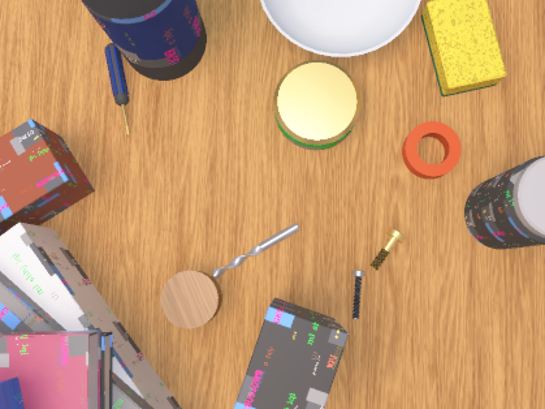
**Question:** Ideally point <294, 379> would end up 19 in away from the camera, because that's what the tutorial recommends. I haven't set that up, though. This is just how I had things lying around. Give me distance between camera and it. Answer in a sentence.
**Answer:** The range from the camera to point <294, 379> is 17.4 in.

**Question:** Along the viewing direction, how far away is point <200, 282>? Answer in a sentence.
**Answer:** Seen from the camera, point <200, 282> lies at a depth of 22.9 in.

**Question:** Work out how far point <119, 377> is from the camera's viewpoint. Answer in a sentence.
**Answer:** Point <119, 377> sits 20.9 in from the camera.

